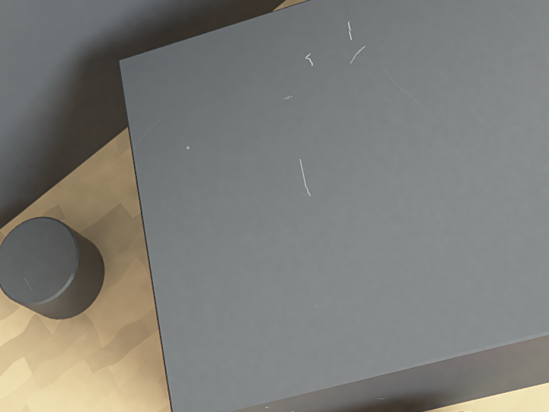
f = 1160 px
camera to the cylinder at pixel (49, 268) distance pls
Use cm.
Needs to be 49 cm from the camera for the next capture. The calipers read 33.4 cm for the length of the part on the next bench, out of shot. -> 41.3 cm
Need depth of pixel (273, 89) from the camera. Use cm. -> 35.7 cm
